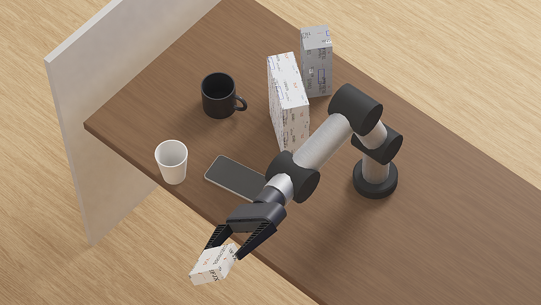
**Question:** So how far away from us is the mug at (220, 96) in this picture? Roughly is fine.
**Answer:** Looks like 3.9 m.

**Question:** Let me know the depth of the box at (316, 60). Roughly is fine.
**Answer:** Roughly 3.7 m.

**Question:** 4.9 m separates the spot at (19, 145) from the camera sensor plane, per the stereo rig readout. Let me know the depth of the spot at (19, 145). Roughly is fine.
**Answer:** It's 4.9 m, as stated.

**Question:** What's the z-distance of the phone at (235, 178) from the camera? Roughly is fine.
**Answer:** The depth is 4 m.

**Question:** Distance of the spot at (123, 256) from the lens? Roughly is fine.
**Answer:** The depth is 4.7 m.

